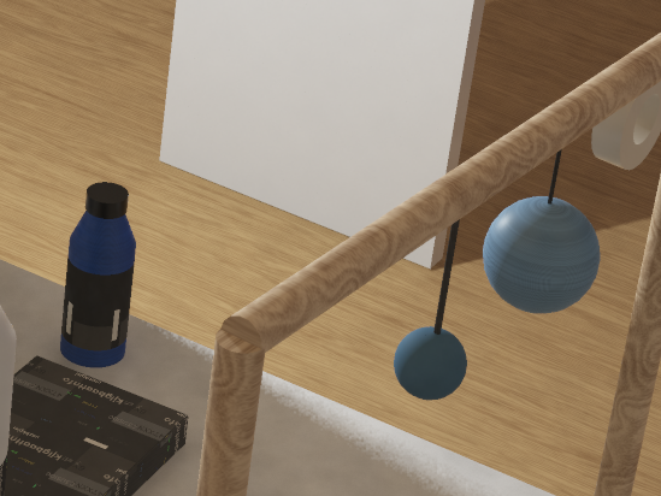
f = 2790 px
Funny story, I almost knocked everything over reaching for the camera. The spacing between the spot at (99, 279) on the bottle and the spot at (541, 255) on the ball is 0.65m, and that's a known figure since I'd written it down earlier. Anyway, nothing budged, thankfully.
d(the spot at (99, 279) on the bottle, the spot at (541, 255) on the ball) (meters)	0.65
